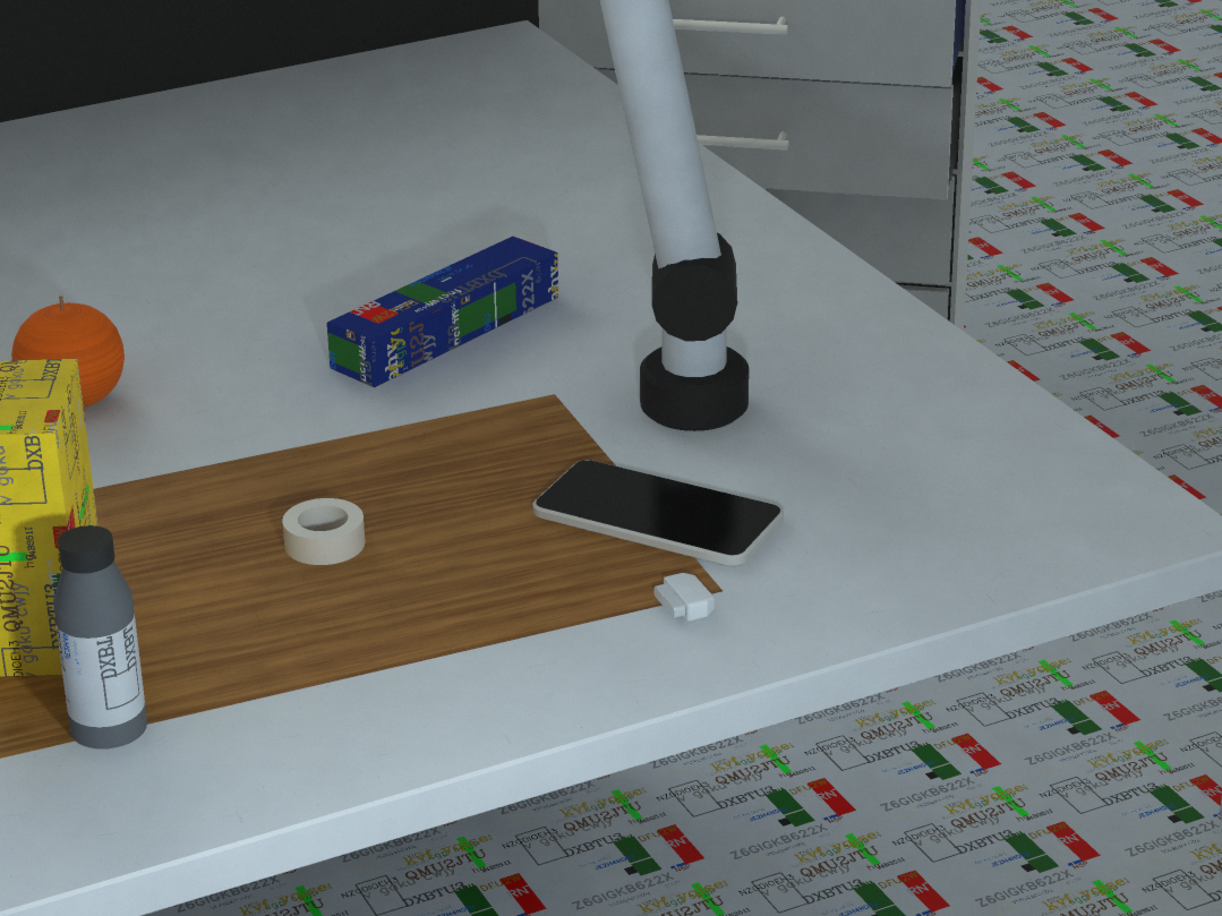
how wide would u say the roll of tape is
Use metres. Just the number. 0.05
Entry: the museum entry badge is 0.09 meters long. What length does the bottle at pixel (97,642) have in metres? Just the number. 0.13
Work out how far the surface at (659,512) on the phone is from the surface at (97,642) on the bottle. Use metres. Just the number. 0.4
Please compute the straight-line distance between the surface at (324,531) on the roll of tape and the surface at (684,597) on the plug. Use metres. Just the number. 0.24
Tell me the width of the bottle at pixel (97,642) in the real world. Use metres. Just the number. 0.04
